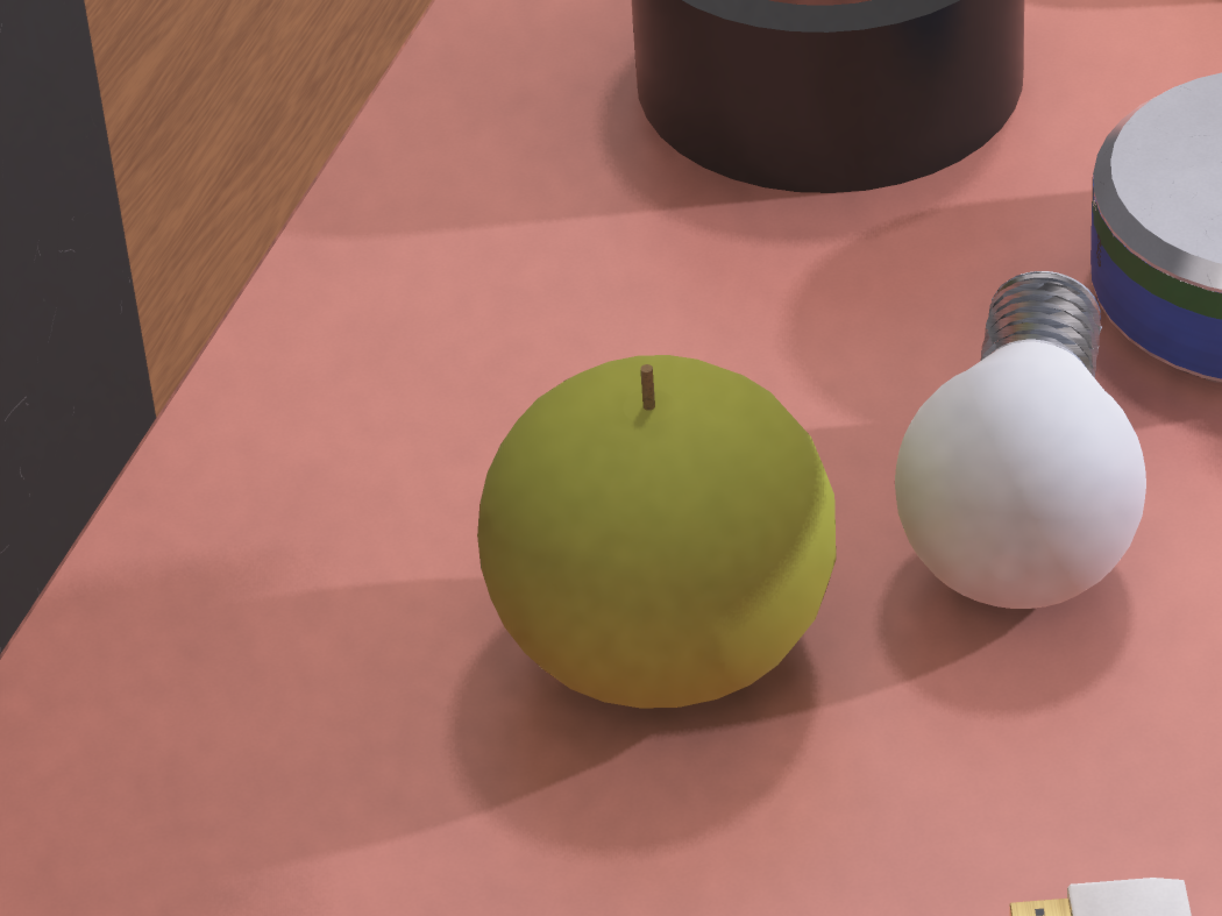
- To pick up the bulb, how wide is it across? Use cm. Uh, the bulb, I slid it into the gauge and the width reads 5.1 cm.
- 5.1 cm
